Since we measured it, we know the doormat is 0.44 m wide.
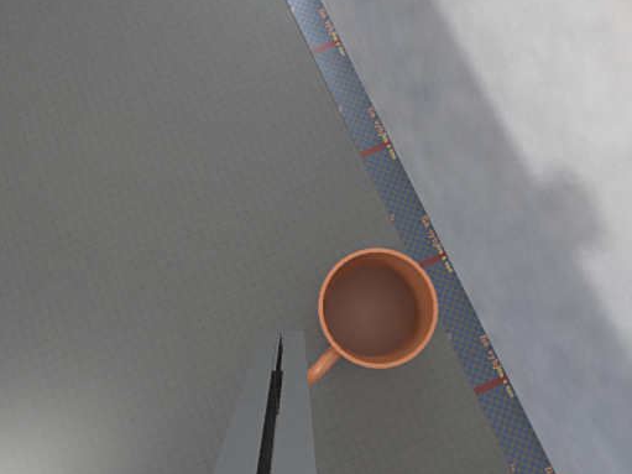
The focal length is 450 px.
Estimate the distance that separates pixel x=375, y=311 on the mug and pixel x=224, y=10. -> around 0.348 m
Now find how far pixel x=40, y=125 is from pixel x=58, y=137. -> around 0.025 m
